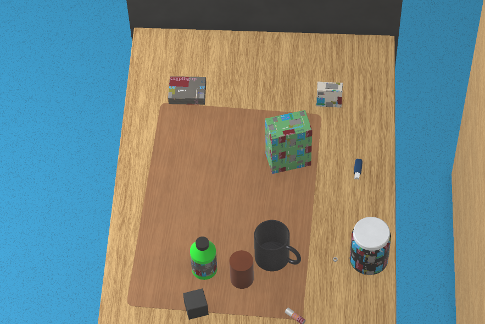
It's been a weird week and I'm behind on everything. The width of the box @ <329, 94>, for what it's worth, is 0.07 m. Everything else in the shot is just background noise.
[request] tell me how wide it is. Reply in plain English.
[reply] The answer is 0.07 m.
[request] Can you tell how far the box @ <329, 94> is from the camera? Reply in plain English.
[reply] 4.02 m from the camera.
